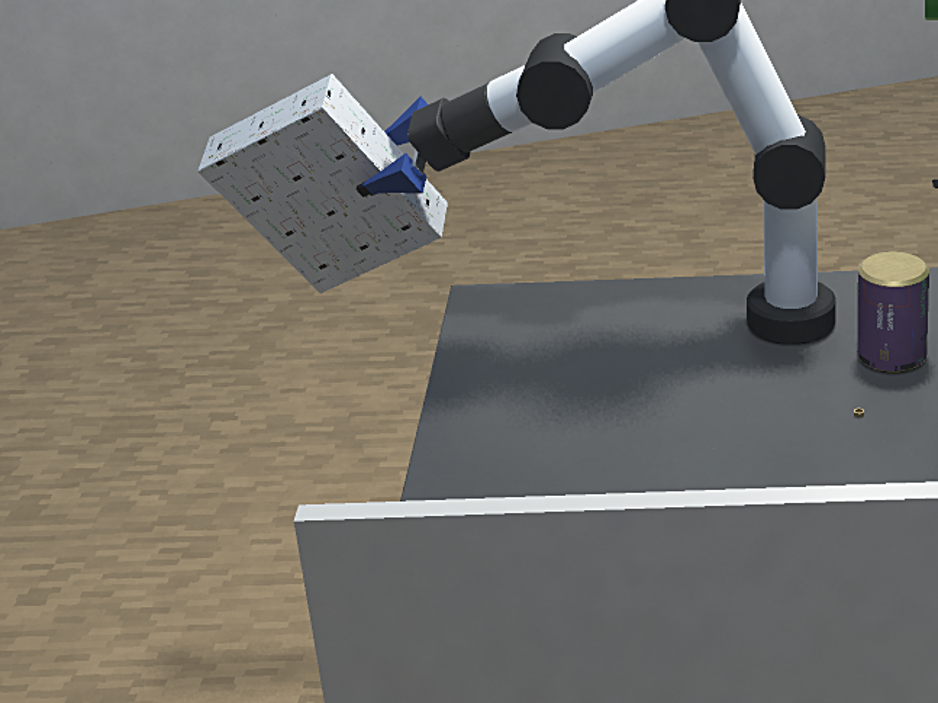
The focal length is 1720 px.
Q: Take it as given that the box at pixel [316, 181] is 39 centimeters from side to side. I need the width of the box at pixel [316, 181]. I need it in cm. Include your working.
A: True span ≈ 39.0 cm (as stated)
Answer: 39.0 cm
